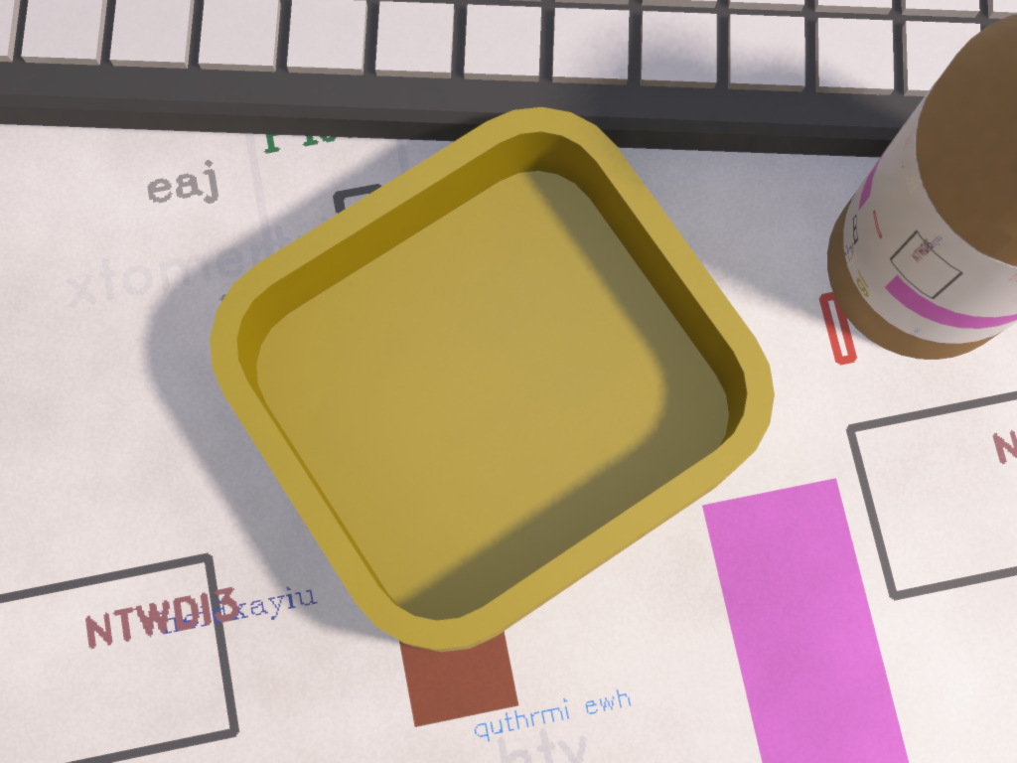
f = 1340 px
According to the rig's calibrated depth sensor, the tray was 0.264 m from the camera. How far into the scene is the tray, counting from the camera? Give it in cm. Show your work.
Distance from the camera = 26.4 cm (your figure)
Answer: 26.4 cm
